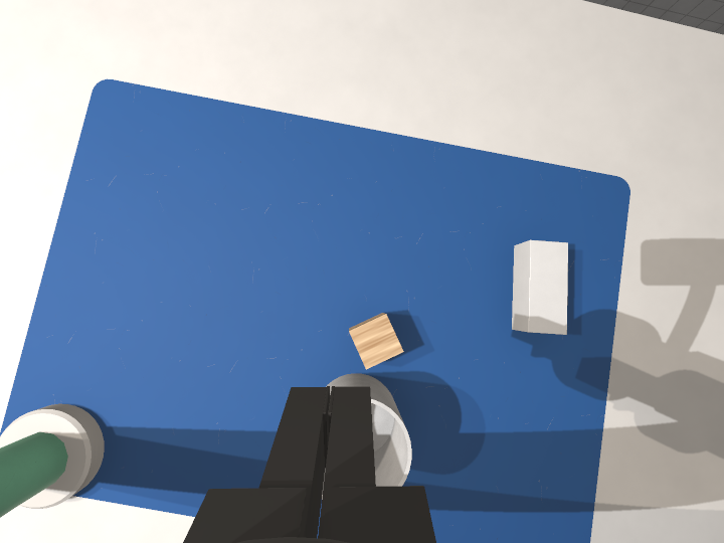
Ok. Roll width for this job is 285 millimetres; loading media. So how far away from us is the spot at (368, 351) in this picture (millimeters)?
roughly 323 millimetres

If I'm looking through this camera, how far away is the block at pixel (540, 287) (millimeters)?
roughly 337 millimetres

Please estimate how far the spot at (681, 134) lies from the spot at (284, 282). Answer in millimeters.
roughly 474 millimetres

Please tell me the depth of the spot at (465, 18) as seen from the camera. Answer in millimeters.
roughly 398 millimetres

